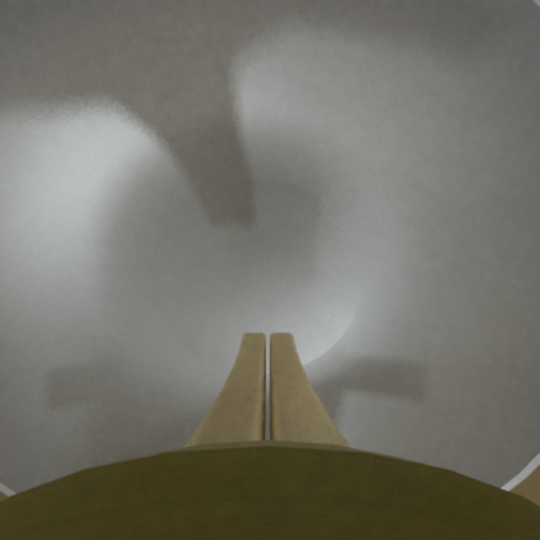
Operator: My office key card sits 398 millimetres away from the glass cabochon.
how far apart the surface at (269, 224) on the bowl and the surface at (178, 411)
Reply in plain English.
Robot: 82 millimetres or so.
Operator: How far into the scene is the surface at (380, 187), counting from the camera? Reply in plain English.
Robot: Estimated at 110 millimetres.
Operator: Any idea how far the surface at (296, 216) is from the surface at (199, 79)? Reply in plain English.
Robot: About 48 millimetres, straight-line.
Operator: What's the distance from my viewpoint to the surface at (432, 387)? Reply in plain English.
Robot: That's 124 millimetres.
